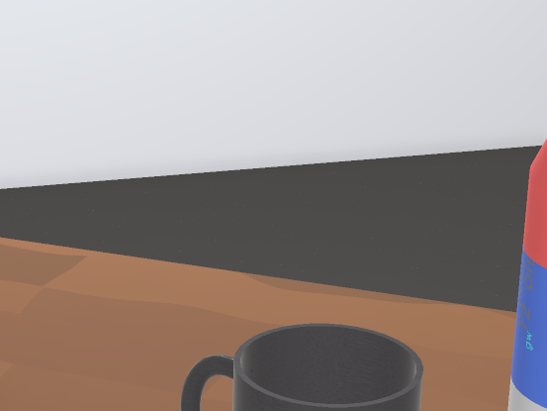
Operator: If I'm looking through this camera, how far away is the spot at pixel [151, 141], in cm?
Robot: Looks like 383.8 centimetres.
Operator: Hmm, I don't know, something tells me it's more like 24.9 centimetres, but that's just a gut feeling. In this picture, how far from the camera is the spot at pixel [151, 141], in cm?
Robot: Around 383.8 centimetres.
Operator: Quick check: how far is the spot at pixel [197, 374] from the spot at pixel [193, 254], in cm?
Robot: About 265.7 centimetres, straight-line.
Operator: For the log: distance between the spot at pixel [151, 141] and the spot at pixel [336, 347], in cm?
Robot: approx 310.1 centimetres
